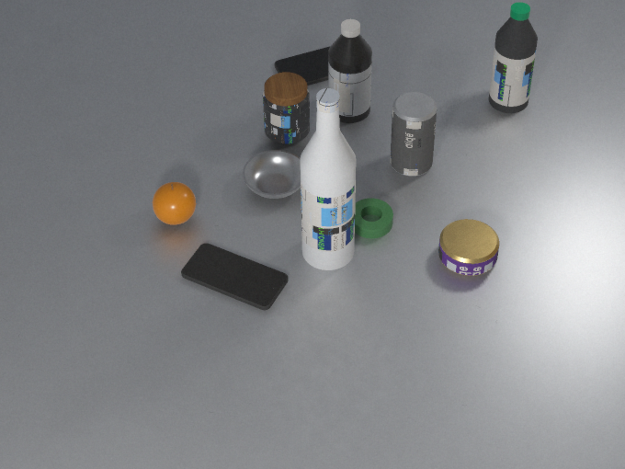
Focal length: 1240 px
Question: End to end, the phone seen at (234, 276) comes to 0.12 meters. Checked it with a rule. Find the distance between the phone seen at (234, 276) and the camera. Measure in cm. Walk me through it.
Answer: Real size ≈ 12.0 cm (from the question)
Endpoints: (191, 258), (279, 293)
Apparent size = √((279 - 191)² + (293 - 258)²) = 95 px
Distance = focal length · real size / apparent size = 1240 · 12.0 / 95 = 156.6 cm
